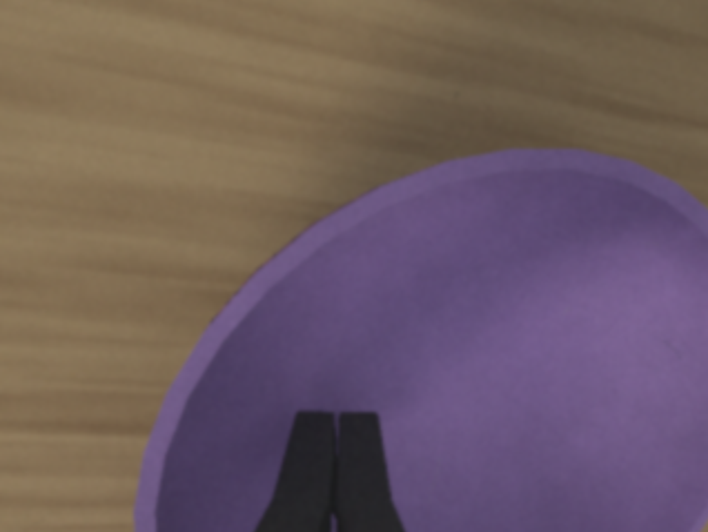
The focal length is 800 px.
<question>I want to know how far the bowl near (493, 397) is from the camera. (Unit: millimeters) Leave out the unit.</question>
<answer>159</answer>
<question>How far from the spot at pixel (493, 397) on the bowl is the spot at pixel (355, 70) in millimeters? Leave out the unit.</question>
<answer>70</answer>
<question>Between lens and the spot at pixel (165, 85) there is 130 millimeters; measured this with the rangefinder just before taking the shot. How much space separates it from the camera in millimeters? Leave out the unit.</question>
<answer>130</answer>
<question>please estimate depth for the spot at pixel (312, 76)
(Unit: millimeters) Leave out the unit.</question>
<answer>137</answer>
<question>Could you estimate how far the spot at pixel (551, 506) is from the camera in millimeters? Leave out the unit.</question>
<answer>183</answer>
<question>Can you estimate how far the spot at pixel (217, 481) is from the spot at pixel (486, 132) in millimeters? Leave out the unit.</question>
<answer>82</answer>
